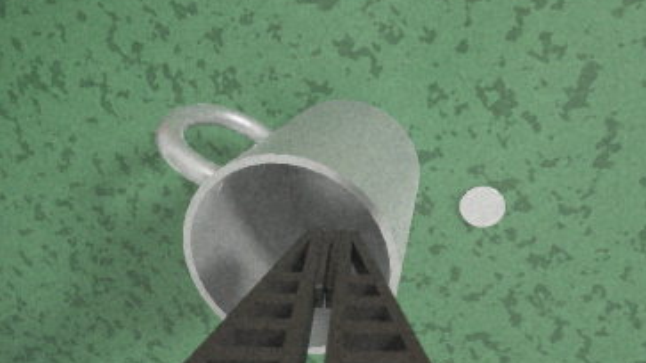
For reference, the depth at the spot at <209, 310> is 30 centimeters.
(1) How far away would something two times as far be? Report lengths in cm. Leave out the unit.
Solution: 60
